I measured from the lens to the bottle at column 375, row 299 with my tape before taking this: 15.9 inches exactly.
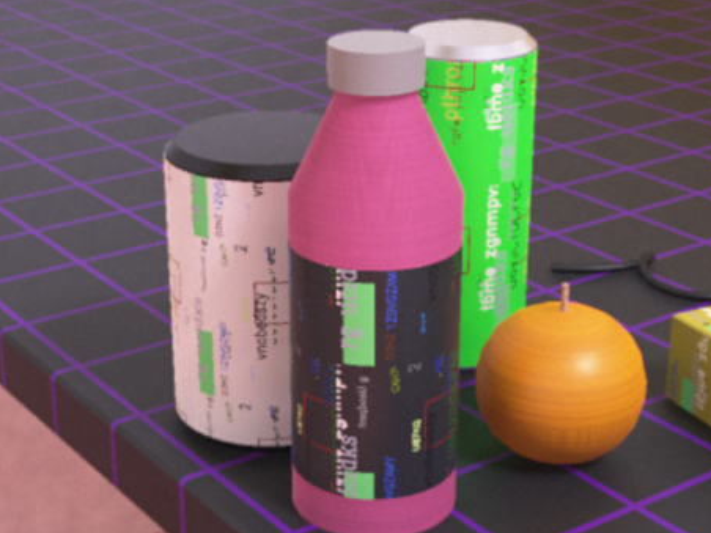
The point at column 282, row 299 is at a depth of 17.9 inches.
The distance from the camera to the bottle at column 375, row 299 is 15.9 inches.
